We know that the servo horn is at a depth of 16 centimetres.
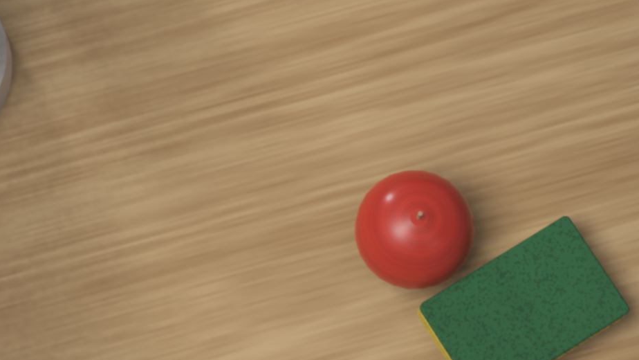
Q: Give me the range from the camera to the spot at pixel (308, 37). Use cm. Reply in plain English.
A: Close to 117.4 cm.
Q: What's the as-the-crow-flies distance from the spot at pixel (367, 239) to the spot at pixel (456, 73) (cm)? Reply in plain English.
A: I get 13.9 cm.
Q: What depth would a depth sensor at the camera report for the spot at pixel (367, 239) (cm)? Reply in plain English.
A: The depth is 109.4 cm.
